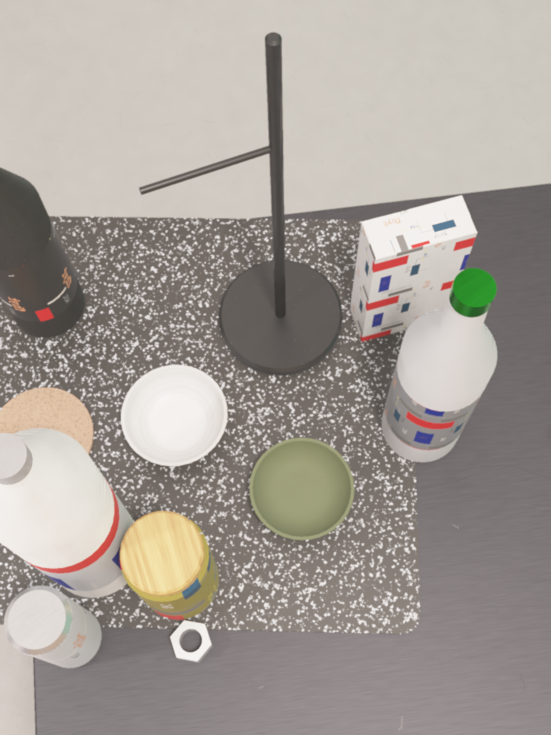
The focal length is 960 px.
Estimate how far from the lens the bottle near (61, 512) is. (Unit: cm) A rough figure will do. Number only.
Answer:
66
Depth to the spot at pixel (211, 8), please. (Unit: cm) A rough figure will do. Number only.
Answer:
217
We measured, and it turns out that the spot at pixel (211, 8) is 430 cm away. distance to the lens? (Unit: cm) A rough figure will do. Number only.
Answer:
430
